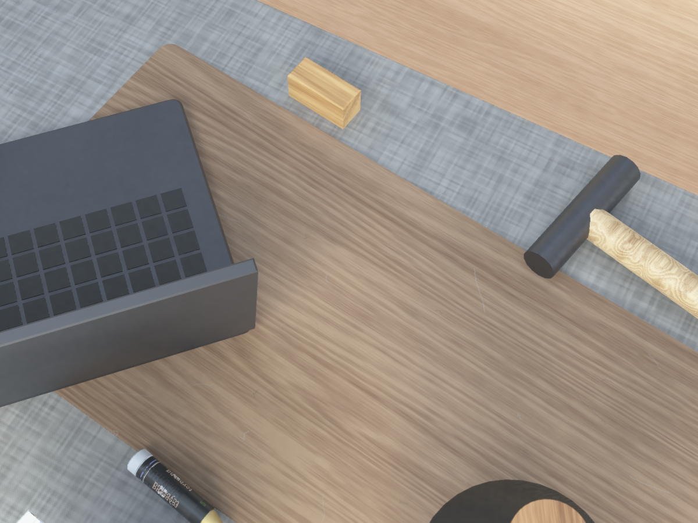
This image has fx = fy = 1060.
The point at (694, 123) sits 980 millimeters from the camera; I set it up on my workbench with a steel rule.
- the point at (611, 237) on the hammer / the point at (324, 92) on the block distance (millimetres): 194
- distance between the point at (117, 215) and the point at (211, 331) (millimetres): 111
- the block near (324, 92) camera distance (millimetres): 656
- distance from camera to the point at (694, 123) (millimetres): 980
